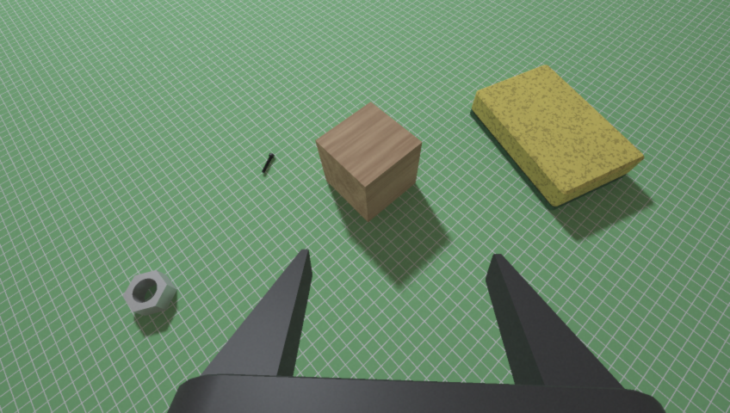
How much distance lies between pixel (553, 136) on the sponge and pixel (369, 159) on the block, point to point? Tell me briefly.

I'd say 14.6 cm.

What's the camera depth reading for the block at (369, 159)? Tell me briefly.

About 22.8 cm.

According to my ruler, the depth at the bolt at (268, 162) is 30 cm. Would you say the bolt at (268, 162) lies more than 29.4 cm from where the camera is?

yep

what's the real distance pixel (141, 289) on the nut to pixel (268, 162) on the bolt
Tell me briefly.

It comes to 13.6 cm.

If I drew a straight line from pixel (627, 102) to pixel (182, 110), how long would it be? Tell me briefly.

42.6 cm

